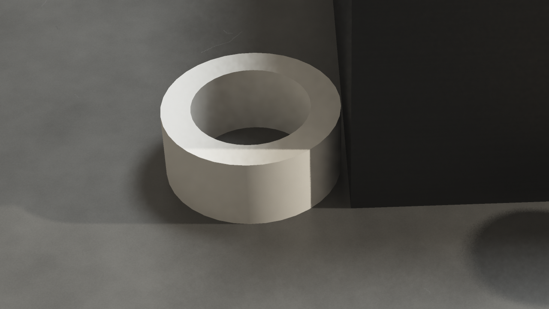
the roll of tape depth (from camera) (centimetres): 82.8
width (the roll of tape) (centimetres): 11.1
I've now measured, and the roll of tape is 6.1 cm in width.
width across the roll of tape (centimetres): 6.1
